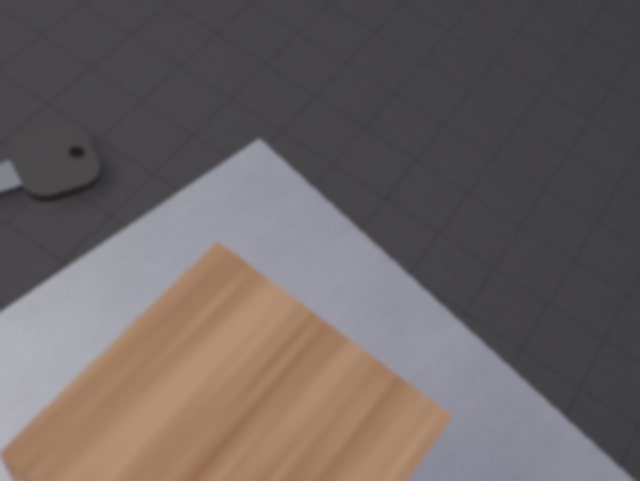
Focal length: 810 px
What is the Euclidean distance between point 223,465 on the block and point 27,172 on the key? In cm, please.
Approx. 11.1 centimeters.
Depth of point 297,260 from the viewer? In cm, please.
Approx. 20.6 centimeters.
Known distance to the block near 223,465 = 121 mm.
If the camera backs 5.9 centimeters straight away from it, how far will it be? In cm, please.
18 centimeters.
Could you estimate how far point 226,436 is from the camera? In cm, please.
Approx. 12.4 centimeters.
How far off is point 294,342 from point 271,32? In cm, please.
Approx. 13.7 centimeters.
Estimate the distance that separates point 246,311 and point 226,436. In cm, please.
Approx. 2.3 centimeters.
